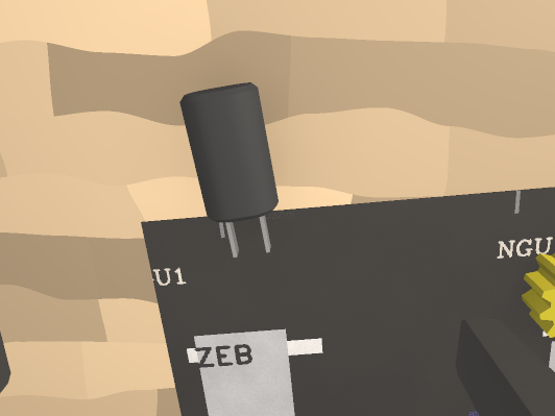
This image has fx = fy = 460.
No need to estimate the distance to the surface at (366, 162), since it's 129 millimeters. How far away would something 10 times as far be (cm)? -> Going by the figure you gave, it's 129 centimetres.
